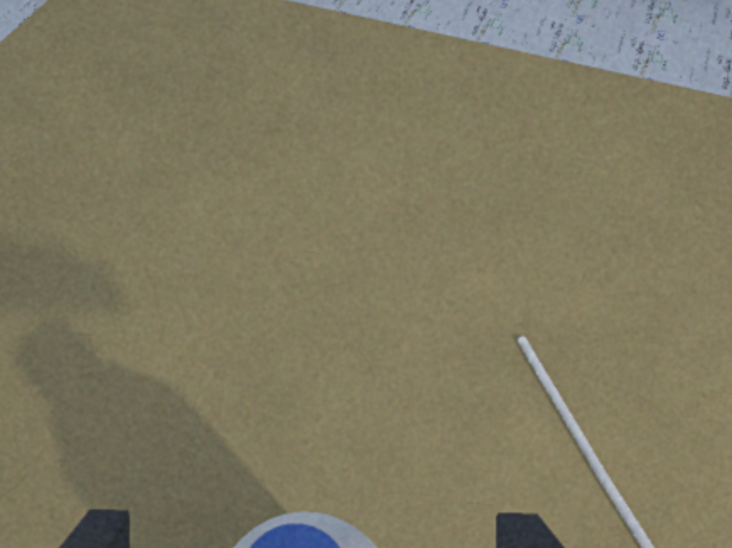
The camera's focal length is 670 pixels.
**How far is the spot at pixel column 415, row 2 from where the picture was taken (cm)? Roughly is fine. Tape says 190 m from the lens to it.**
That 190 m doesn't fit this picture. I'd estimate 194 cm.

